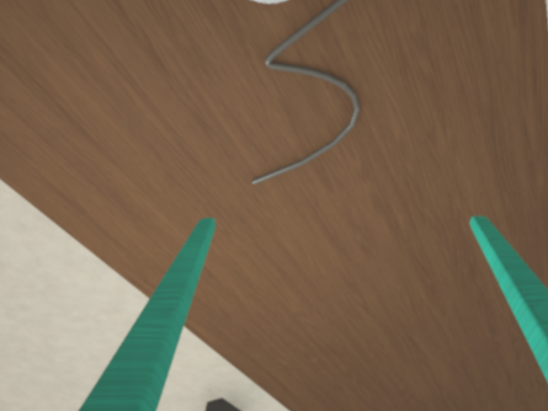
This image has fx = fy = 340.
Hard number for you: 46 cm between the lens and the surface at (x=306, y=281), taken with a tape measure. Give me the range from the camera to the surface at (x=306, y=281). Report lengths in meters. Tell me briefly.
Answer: The camera is 0.46 meters from the surface at (x=306, y=281).
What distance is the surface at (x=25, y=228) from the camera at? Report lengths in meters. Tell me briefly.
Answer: Depth: 1.252 meters.
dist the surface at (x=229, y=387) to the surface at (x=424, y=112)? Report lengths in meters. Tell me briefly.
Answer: 1.897 meters
